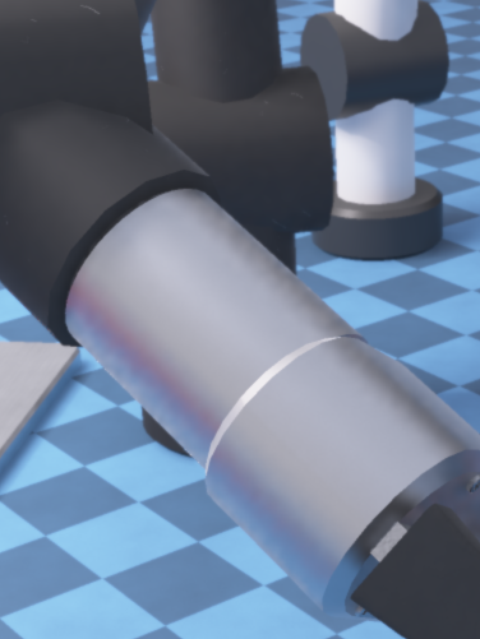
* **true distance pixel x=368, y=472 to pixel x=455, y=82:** 121.1 centimetres.
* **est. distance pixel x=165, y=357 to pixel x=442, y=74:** 71 centimetres.
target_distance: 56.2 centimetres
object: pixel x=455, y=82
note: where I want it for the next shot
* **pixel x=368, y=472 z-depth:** 40 centimetres.
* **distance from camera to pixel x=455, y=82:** 157.3 centimetres.
